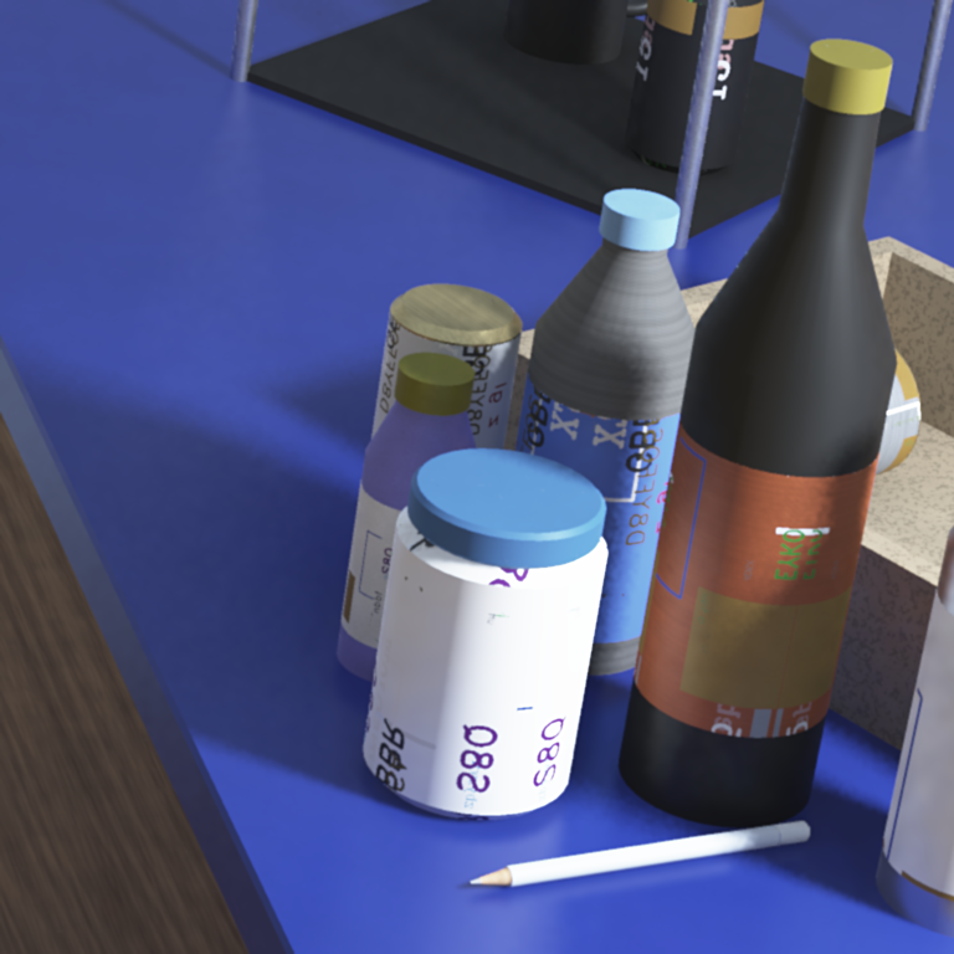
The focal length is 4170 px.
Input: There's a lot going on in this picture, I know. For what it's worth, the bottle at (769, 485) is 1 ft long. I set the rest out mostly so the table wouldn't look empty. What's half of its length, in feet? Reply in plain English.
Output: That comes to 0.5 ft.
